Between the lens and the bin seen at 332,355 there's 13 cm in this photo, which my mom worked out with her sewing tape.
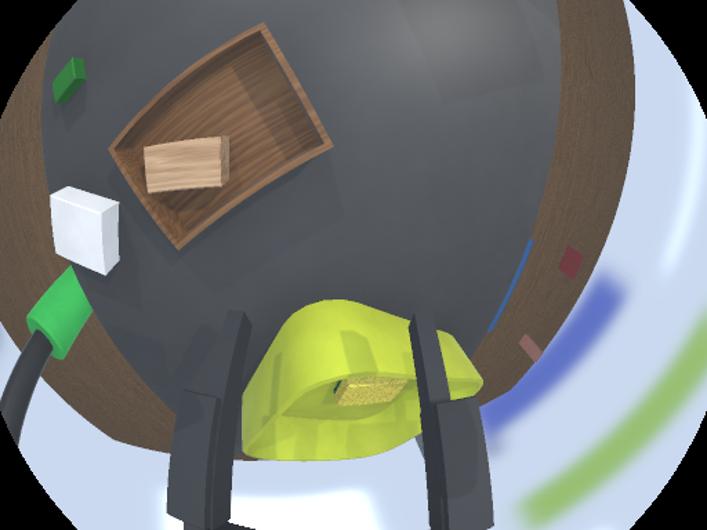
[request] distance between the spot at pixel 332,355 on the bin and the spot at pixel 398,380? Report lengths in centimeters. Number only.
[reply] 13
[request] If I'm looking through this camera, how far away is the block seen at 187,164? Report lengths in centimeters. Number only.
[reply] 8
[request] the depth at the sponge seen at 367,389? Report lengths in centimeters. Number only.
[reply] 22
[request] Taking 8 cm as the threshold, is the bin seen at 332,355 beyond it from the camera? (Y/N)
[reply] Y
